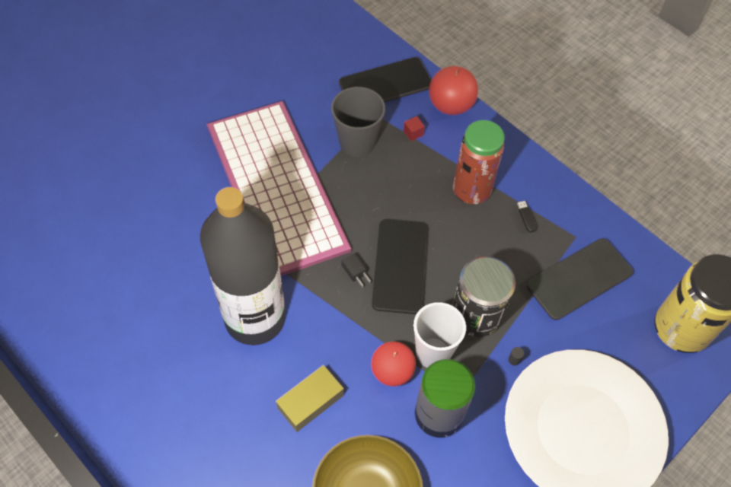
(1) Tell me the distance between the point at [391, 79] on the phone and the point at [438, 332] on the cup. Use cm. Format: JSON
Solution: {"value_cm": 47.4}
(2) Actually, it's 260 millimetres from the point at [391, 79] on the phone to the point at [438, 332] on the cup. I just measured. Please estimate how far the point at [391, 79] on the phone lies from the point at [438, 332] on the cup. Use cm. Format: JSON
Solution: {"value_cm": 26}
